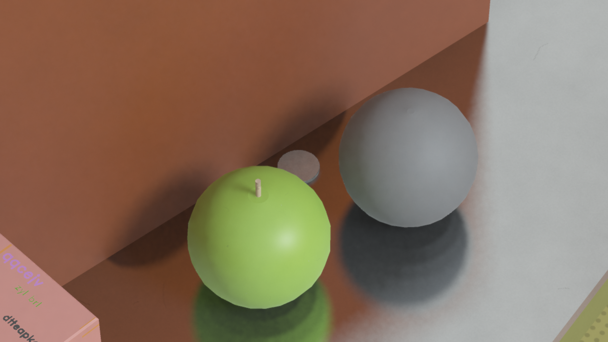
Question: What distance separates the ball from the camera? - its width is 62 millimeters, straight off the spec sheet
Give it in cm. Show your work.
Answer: Actual size ~ 6.2 cm (from the question)
Edge pixels: (338, 157), (478, 157)
Size in the image = 478 - 338 = 140 px
Focal length ~ 2430 px
Distance = focal length * actual size / size in the image = 2430 * 6.2 / 140 = 107.6 cm
